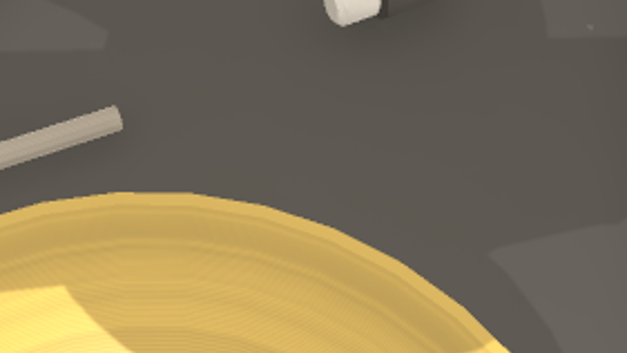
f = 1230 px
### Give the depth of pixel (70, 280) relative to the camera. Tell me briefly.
Around 10.7 in.

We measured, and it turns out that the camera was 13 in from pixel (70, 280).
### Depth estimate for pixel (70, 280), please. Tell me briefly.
The camera is 13 in from pixel (70, 280).

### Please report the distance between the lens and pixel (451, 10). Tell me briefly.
The camera is 17.4 in from pixel (451, 10).

